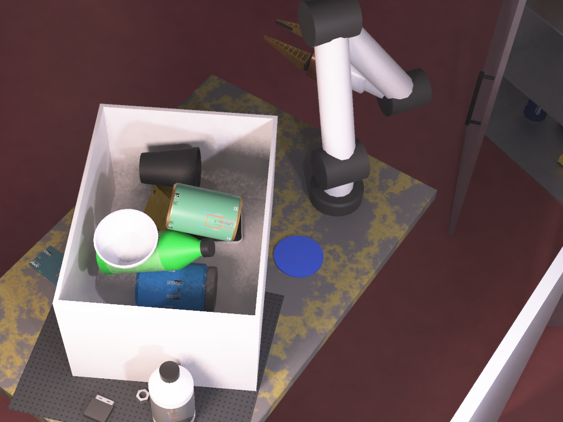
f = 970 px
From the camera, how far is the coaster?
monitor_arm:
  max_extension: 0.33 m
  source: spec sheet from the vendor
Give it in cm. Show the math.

True span ≈ 8.7 cm
Opposite edges: (274, 256), (323, 256)
Span in pixels = 323 - 274 = 49 px
Distance from the camera = focal length · true span / span in pixels = 970 · 8.7 / 49 = 172.2 cm
